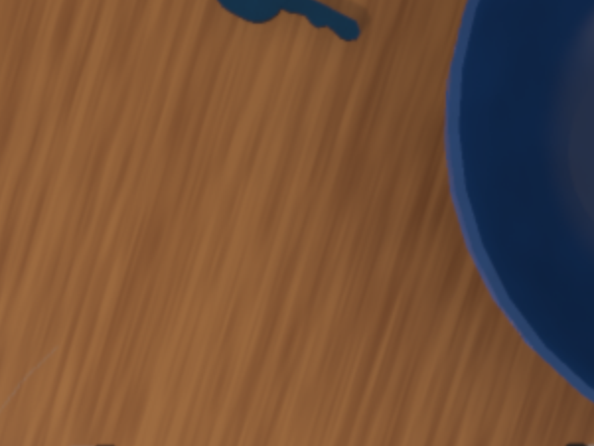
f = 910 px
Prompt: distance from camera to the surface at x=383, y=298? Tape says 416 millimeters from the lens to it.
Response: It's 416 millimeters, as stated.

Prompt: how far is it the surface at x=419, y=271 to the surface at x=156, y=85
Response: I get 146 millimeters.

